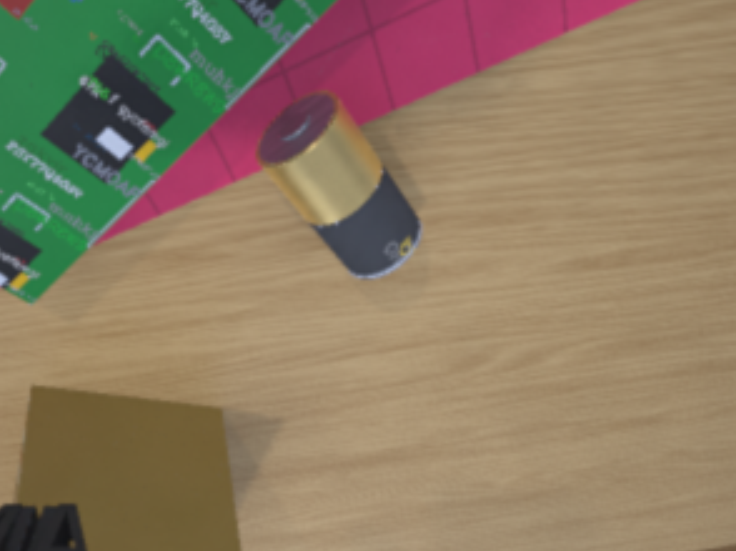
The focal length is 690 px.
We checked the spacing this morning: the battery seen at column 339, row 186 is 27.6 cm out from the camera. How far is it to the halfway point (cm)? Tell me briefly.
Going by the figure you gave, it's 13.8 cm.
